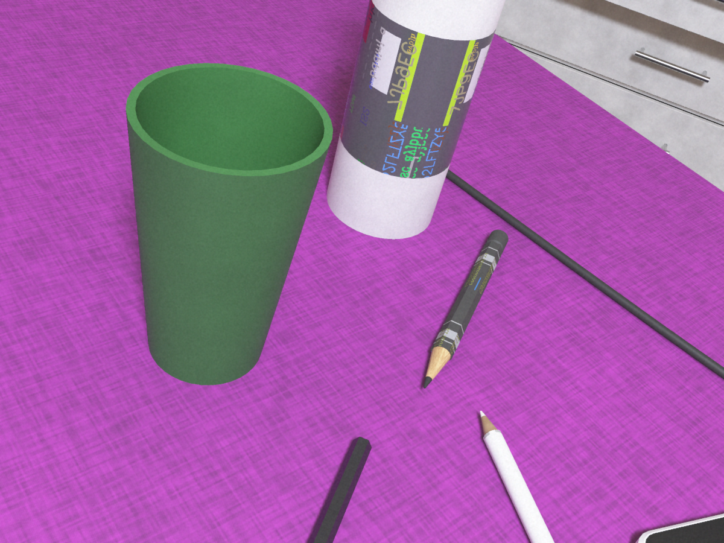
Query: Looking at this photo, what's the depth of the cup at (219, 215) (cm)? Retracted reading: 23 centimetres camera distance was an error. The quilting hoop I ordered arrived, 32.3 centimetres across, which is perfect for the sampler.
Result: roughly 25.7 centimetres
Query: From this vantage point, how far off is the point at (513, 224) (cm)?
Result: roughly 45.2 centimetres
